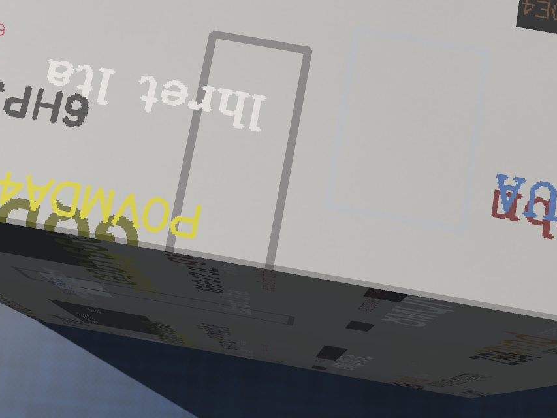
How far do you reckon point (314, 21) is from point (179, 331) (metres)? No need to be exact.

0.16

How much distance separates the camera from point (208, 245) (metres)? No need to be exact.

0.16

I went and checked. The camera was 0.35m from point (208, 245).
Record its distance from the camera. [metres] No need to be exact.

0.35

